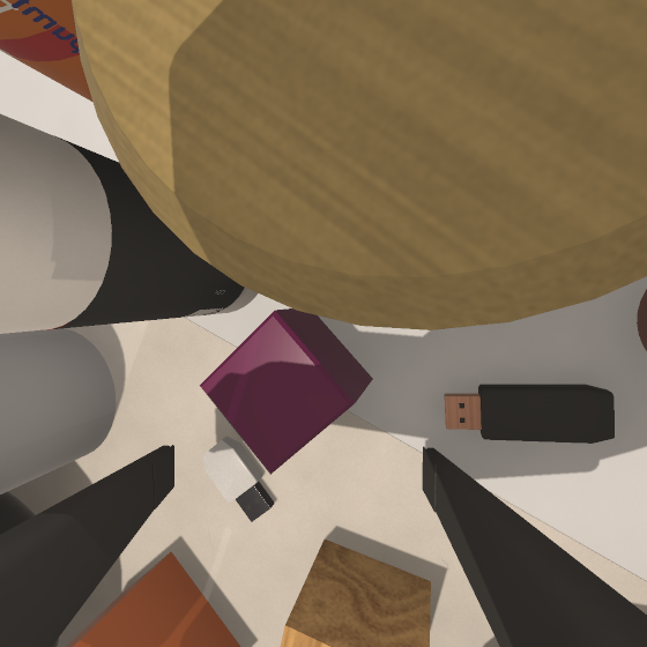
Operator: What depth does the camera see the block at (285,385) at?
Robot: 4.8 inches.
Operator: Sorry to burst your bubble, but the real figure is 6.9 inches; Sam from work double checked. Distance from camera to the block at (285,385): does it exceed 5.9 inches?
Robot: Yes.
